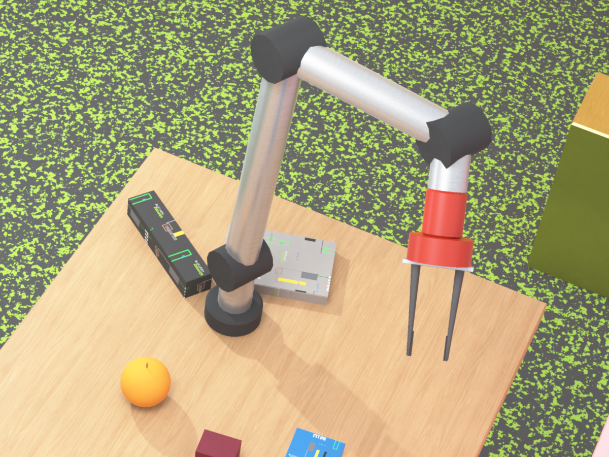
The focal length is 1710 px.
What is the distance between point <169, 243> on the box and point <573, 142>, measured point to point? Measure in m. 1.11 m
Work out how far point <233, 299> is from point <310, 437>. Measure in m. 0.34 m
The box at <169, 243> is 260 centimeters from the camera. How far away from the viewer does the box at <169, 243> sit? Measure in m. 2.6 m
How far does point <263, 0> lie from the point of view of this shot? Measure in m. 4.17 m
